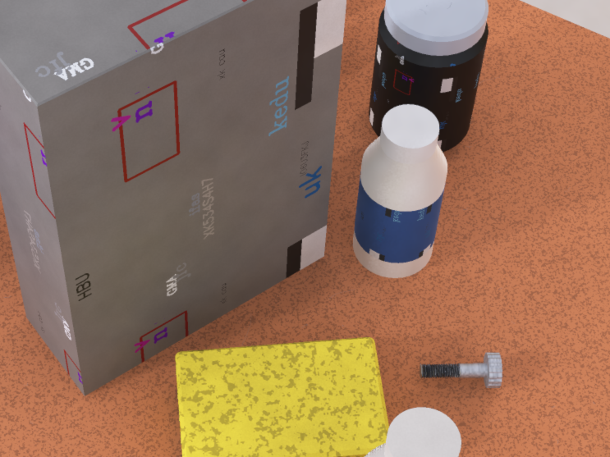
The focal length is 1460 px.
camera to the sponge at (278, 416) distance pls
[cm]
73.4 centimeters
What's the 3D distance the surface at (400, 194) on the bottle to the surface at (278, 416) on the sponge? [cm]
13.5 centimeters
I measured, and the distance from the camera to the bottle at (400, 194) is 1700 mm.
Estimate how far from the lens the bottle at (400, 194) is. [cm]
170 centimeters
